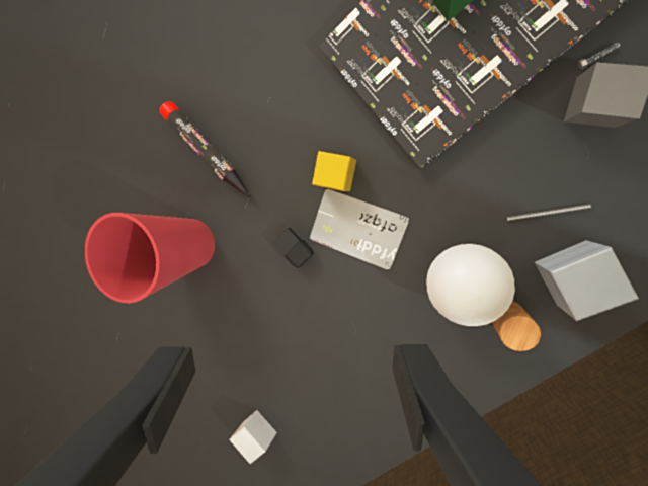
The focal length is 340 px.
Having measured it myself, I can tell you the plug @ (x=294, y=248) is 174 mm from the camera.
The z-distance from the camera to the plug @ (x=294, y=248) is 174 mm.
